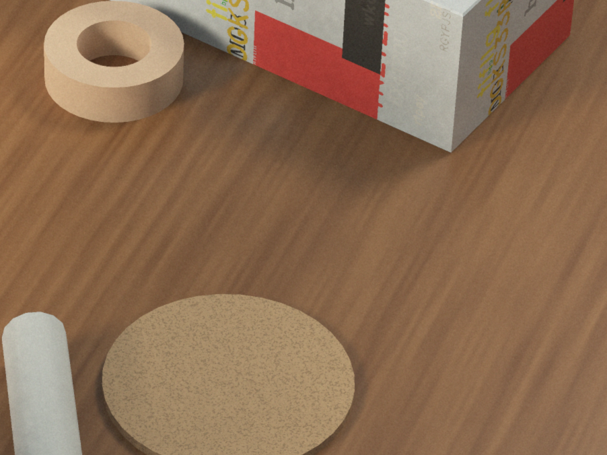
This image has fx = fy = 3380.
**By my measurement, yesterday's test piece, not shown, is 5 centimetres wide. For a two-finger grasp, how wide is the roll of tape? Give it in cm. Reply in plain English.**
6 centimetres wide.

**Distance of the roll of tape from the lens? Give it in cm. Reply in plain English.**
142 centimetres or so.

